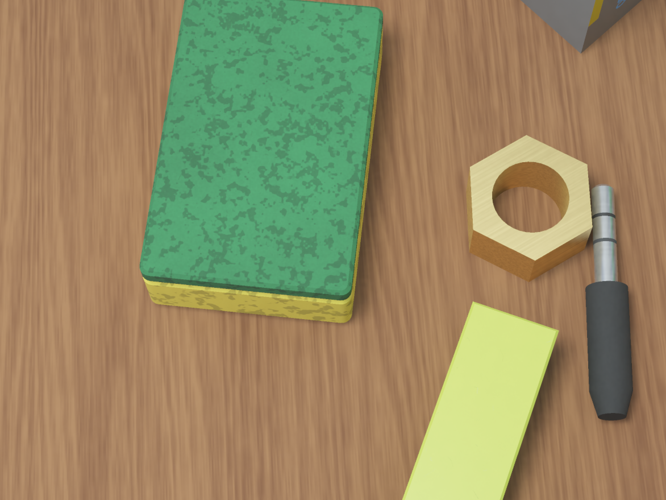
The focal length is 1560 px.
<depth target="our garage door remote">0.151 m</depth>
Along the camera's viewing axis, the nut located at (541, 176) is 0.433 m out.
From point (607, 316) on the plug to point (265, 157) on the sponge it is 0.101 m.
